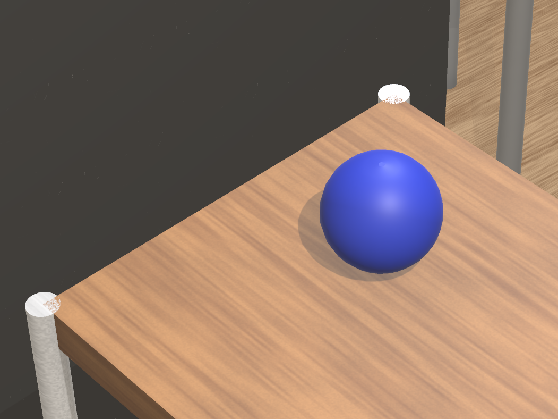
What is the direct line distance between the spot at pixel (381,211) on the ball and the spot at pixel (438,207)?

2.1 cm

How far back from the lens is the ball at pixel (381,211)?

58.9 cm

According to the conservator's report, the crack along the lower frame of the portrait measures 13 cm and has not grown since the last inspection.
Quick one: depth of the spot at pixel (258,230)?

63.3 cm

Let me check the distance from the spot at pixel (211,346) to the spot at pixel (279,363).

2.3 cm

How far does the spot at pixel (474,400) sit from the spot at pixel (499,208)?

8.8 cm

